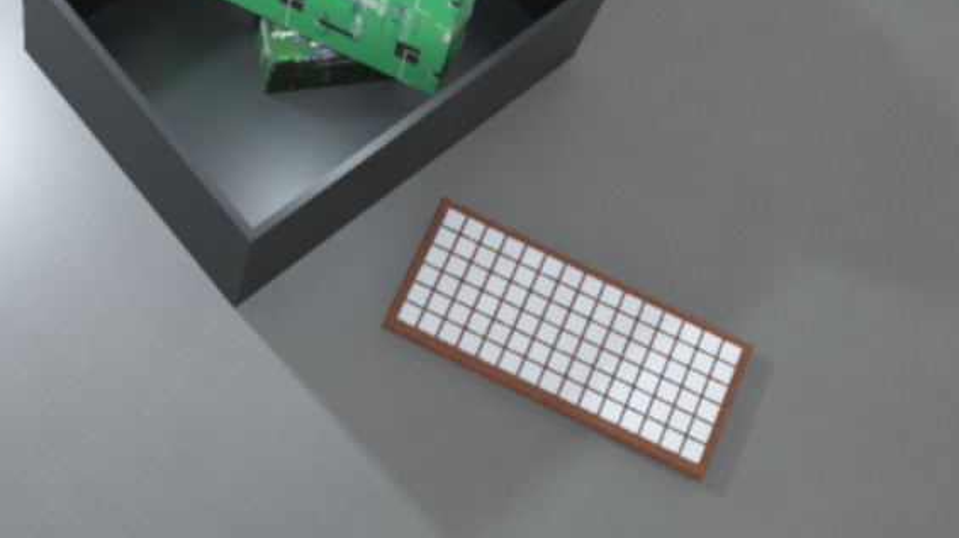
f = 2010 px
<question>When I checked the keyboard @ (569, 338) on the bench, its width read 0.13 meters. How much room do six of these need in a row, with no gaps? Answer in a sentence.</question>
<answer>It works out to 0.78 meters.</answer>
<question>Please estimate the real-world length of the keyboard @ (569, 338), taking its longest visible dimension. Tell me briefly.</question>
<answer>0.3 meters.</answer>
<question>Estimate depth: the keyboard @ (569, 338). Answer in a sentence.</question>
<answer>That's 1.72 meters.</answer>
